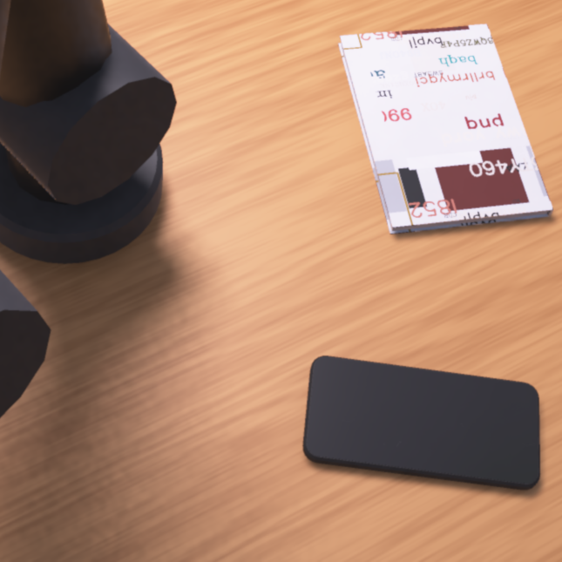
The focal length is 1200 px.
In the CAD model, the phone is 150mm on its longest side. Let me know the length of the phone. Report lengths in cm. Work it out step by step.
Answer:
True span = 15.0 cm (your figure)
There's nothing to calculate: the length is 15.0 cm.
